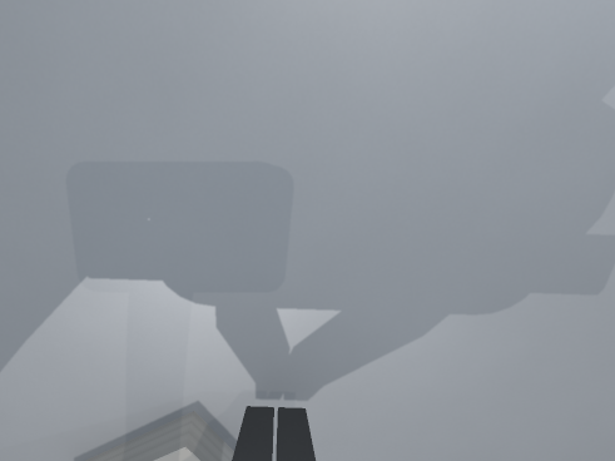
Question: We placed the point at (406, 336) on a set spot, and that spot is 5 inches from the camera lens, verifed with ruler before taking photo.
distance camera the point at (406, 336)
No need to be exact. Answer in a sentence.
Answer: The depth is 5 inches.

